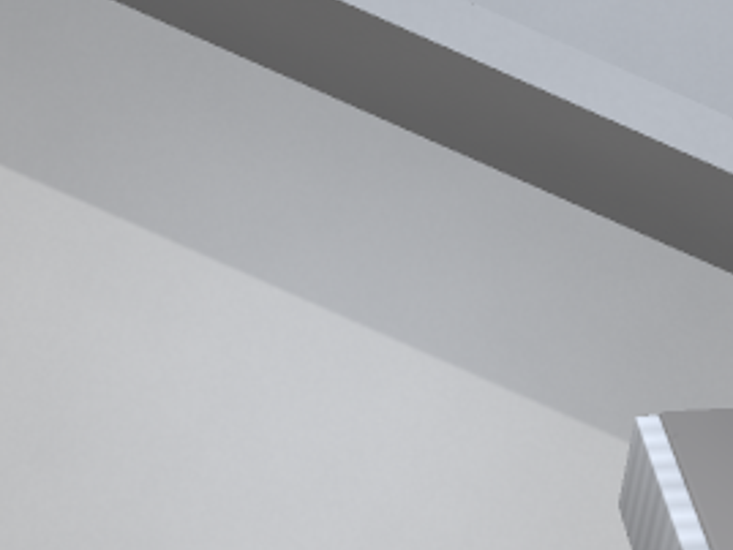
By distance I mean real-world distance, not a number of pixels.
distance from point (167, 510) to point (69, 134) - 4.7 cm.
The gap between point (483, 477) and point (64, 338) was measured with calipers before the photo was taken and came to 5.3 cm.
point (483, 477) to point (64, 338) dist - 5.3 cm.
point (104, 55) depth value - 13.5 cm.
